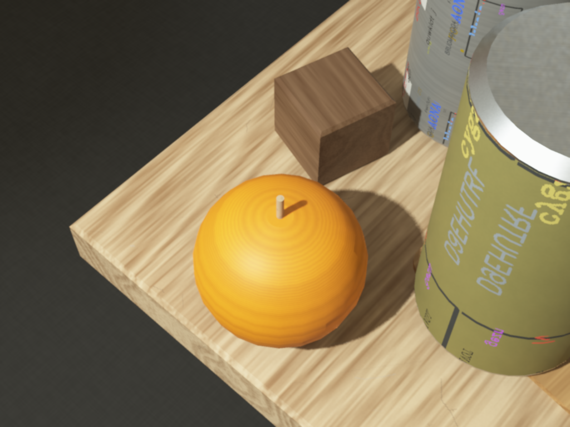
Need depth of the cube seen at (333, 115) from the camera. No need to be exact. 34 centimeters
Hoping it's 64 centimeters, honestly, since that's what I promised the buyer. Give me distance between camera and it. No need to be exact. 34 centimeters
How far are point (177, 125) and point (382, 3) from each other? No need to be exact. 100 centimeters
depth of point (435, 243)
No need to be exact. 28 centimeters
